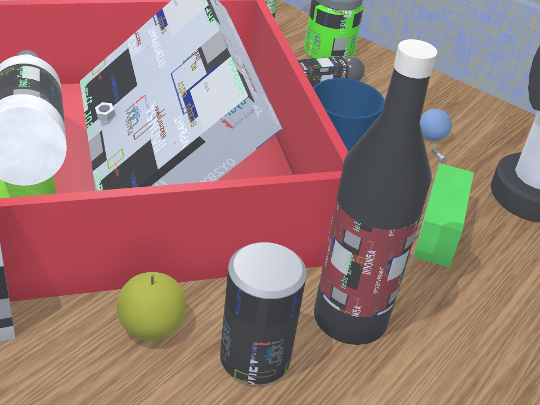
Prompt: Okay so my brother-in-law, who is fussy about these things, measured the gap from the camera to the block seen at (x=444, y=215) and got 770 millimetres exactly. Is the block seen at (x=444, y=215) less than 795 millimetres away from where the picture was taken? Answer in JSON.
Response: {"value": true}

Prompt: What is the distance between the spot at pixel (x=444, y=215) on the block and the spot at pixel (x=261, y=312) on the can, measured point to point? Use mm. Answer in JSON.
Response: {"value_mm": 265}

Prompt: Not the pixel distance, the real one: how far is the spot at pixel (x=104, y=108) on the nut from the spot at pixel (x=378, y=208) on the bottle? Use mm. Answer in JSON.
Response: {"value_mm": 353}

